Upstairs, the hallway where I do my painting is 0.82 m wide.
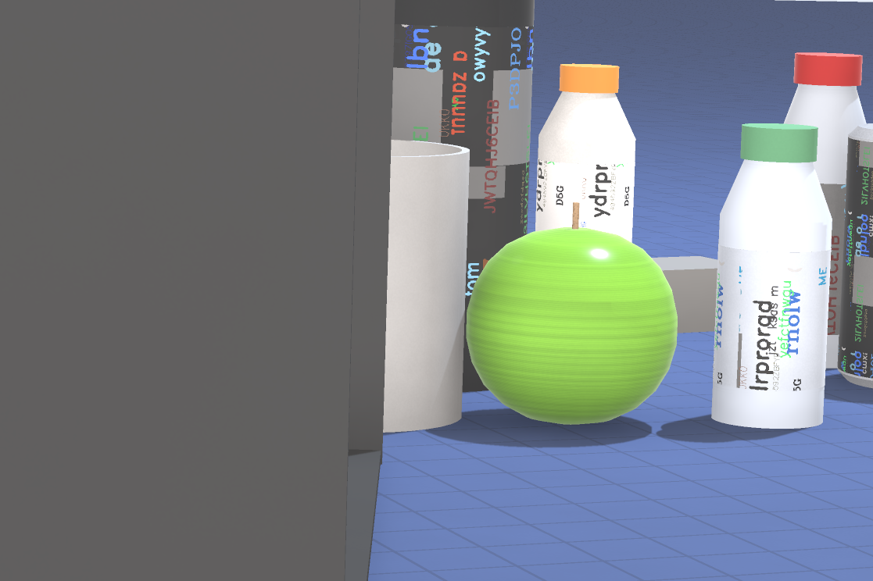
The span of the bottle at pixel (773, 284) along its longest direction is 0.12 m.
